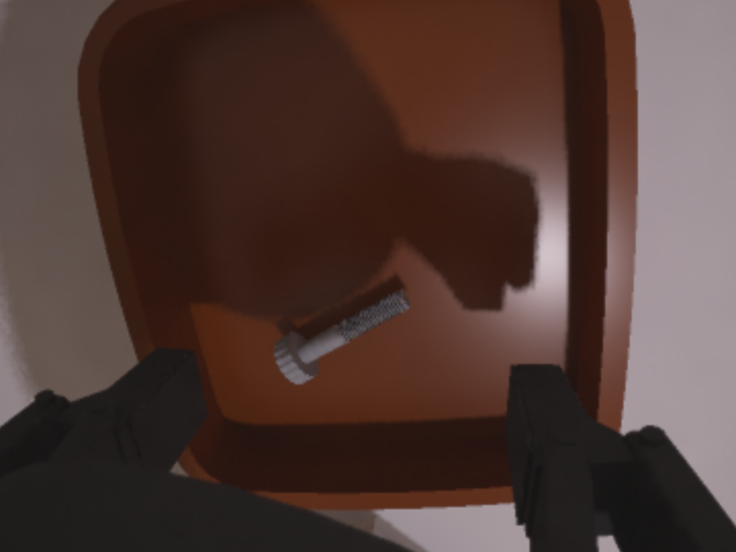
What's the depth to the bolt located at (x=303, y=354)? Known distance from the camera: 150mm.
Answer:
150mm
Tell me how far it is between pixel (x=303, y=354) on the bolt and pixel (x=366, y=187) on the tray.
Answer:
50mm
